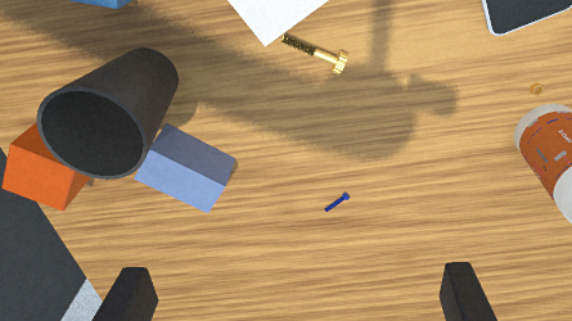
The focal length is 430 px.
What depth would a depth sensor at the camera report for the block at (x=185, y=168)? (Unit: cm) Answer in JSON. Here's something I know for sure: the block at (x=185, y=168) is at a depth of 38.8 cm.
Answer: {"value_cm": 38.8}
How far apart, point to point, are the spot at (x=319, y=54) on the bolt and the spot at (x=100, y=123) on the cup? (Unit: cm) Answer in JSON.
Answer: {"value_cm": 18.4}
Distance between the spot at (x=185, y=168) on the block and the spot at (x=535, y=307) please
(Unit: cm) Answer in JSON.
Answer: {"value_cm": 46.2}
